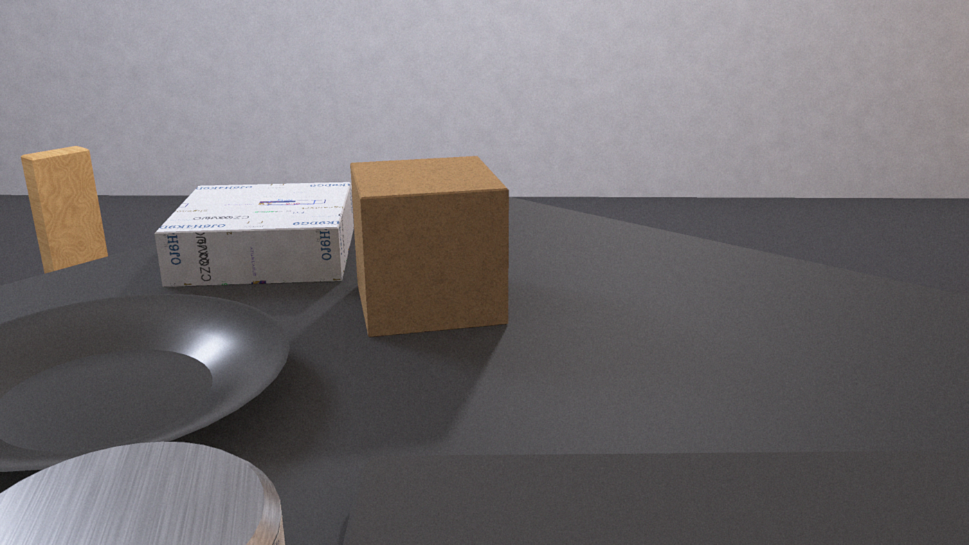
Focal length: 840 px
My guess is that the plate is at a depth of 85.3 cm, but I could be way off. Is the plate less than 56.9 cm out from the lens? Yes
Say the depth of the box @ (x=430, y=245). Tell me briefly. The distance from the camera to the box @ (x=430, y=245) is 39.4 cm.
